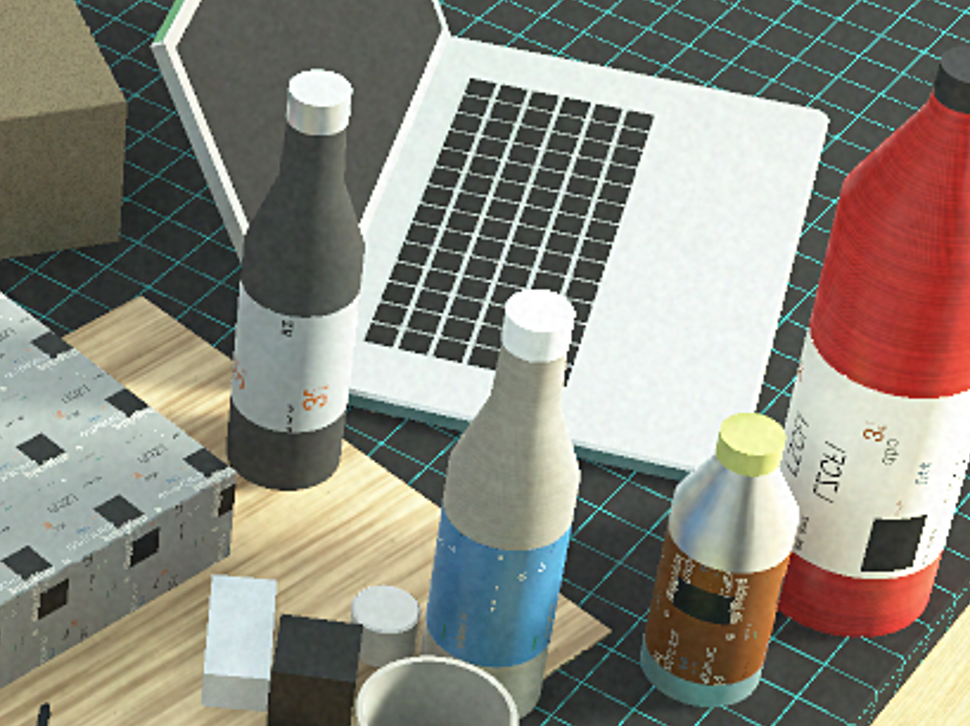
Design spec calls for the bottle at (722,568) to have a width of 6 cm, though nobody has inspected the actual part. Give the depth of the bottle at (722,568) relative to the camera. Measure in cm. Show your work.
True size ≈ 5.5 cm
Edge pixels: (664, 546), (783, 572)
Size in pixels = √((783 - 664)² + (572 - 546)²) = 122 px
Focal length ≈ 3260 px
Depth = focal length × true size / size in pixels = 3260 × 5.5 / 122 = 147.0 cm
